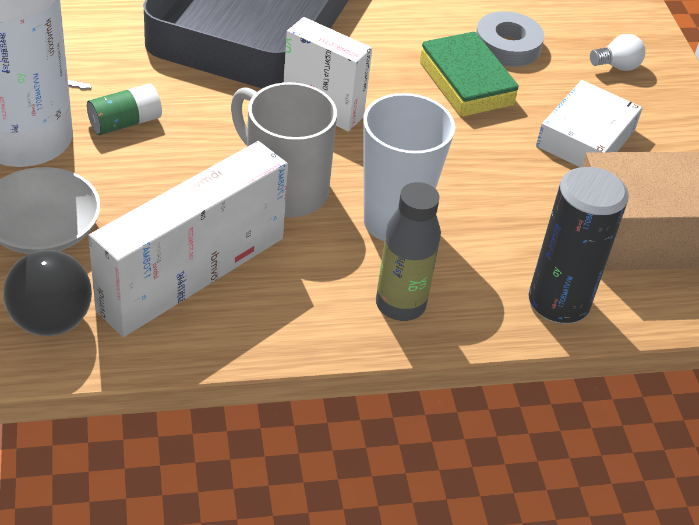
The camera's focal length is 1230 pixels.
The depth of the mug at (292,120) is 109 centimeters.
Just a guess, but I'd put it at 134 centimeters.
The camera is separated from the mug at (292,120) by 109 centimeters.
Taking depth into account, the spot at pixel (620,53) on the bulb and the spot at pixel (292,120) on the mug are 37 centimeters apart.
